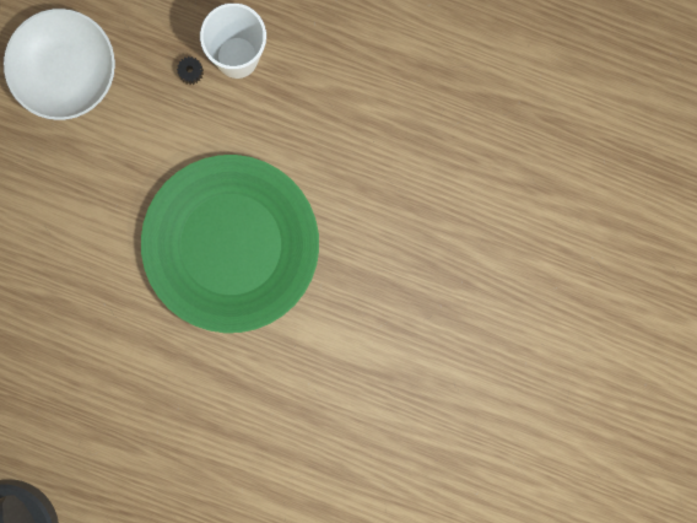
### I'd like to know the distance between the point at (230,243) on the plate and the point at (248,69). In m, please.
Approximately 0.208 metres.

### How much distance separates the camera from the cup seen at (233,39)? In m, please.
Approximately 1.101 metres.

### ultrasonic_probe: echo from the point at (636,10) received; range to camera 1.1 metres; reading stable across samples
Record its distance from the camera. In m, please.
1.1 metres.

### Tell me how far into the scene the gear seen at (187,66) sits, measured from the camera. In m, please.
Approximately 1.041 metres.

